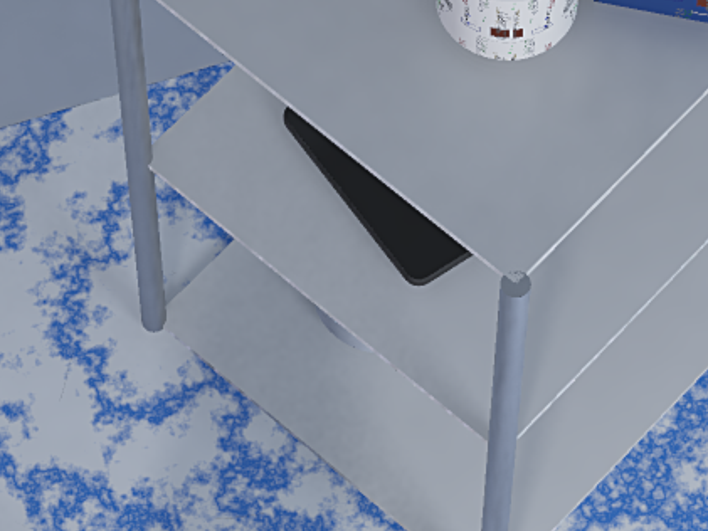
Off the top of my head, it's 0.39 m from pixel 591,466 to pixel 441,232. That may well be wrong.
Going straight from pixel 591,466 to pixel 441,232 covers 0.28 m.
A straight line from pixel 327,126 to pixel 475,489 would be 0.51 m long.
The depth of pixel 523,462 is 2.95 m.
